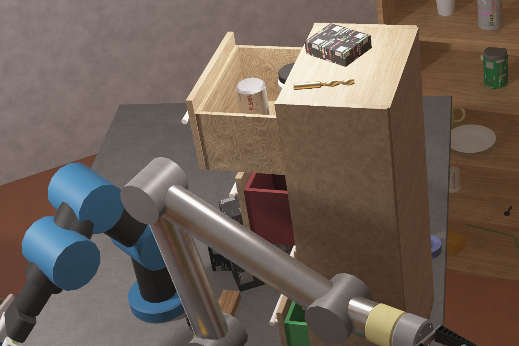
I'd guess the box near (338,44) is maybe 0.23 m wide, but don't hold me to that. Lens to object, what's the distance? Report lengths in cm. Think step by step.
True span ≈ 9.9 cm
Opposite edges: (311, 36), (364, 52)
Span in pixels = √((364 − 311)² + (52 − 36)²) = 55 px
Focal length ≈ 1140 px
Distance from the camera = focal length × true span ÷ span in pixels = 1140 × 9.9 ÷ 55 = 205.2 cm
